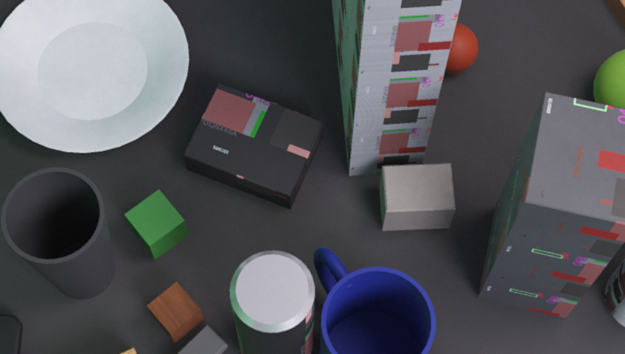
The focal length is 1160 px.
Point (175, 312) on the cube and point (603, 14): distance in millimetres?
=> around 424 millimeters
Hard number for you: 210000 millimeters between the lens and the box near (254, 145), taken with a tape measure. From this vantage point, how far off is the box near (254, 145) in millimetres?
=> I think there's been a mix-up: it looks like 870 millimeters, not 210000 millimeters.
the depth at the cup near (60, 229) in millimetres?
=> around 840 millimeters
